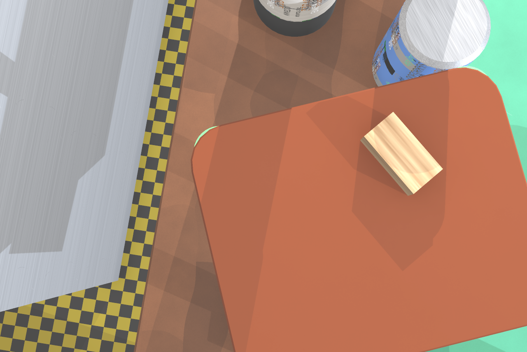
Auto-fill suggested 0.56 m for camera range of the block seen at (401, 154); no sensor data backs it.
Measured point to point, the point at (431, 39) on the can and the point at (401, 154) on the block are 0.14 m apart.
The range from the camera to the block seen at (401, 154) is 0.35 m.
